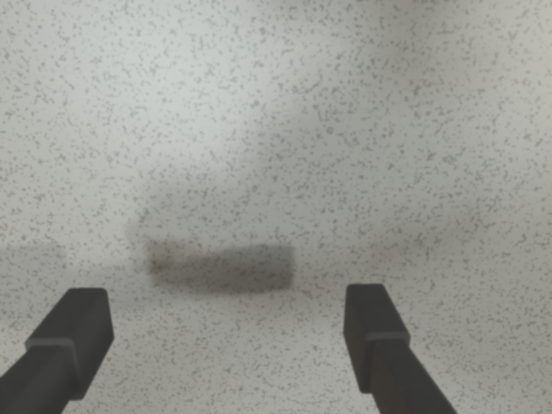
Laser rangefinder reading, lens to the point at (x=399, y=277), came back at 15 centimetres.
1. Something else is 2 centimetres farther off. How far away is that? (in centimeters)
17
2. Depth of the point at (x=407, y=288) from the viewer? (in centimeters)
15.2
